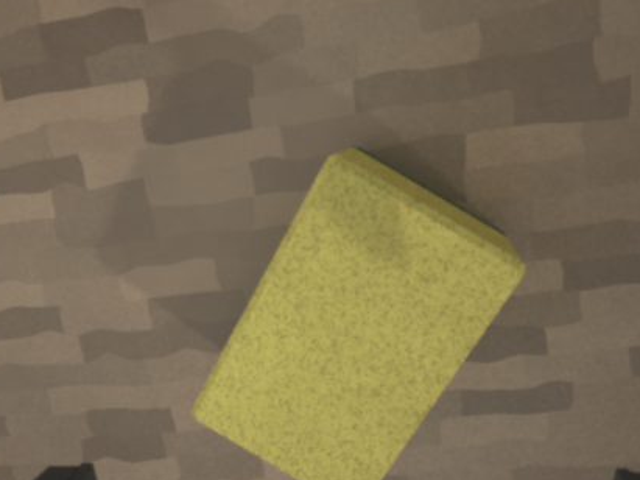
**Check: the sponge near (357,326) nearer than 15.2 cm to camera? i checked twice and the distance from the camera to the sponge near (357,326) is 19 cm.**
no

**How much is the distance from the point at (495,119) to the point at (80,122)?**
about 18.3 cm

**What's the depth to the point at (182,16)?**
about 23.2 cm

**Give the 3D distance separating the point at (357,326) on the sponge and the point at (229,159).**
about 9.9 cm

